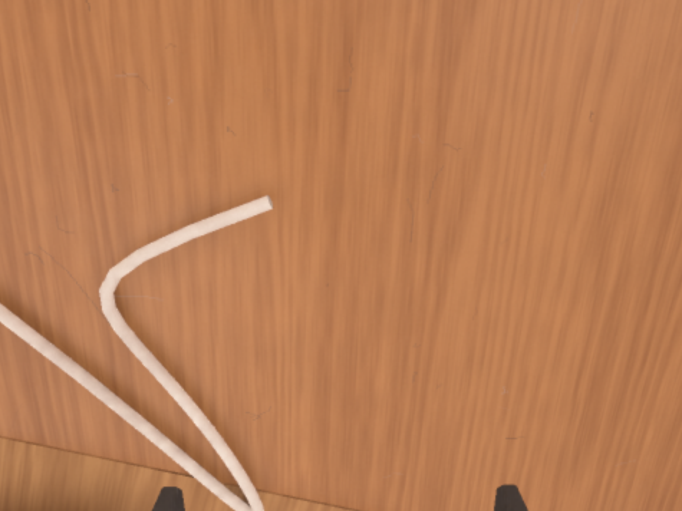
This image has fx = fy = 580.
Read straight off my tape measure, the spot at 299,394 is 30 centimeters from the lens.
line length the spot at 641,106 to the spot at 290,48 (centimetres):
15.2
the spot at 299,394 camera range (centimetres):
30
